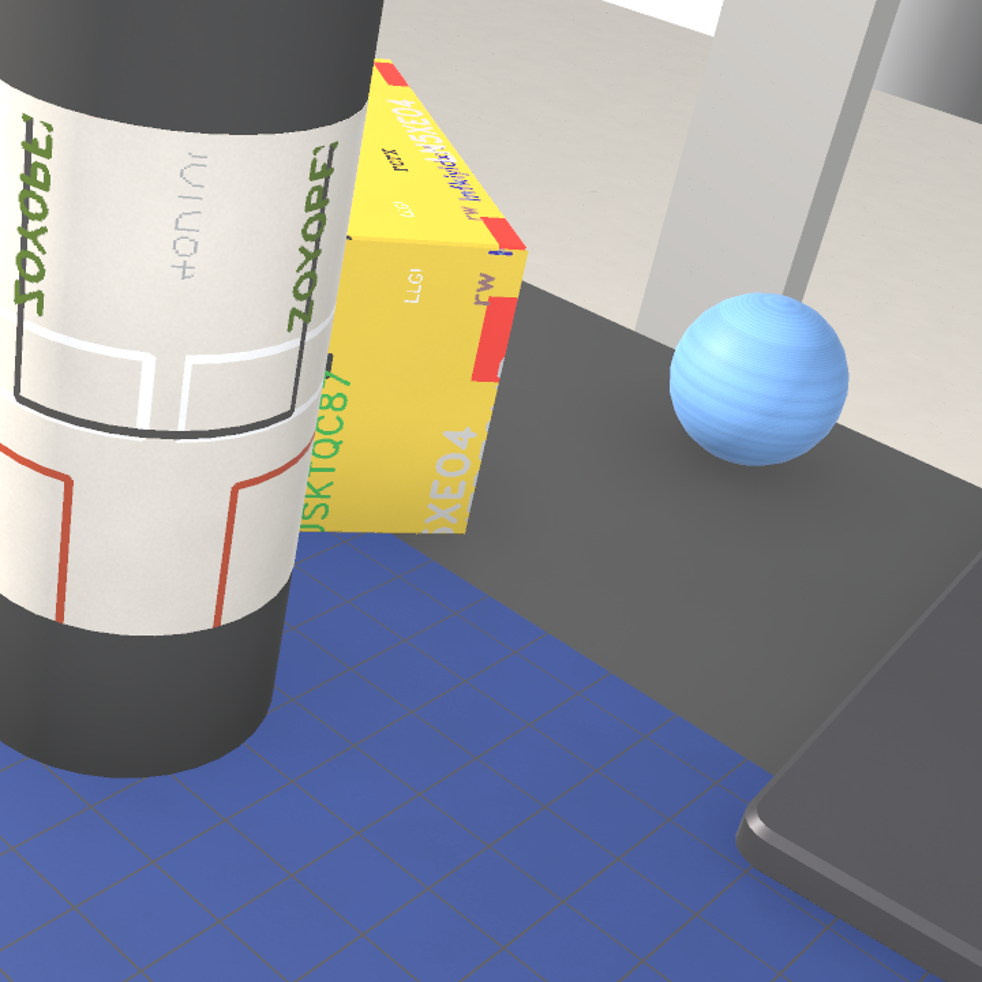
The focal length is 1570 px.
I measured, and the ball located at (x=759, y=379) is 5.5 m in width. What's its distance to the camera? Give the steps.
5.5 m can't be right, so I'll go by the picture.
Physical size ≈ 5.5 cm
Endpoints: (696, 441), (822, 316)
Size in pixels = √((822 − 696)² + (441 − 316)²) = 177 px
Distance = focal length × physical size / size in pixels = 1570 × 5.5 / 177 = 48.8 cm
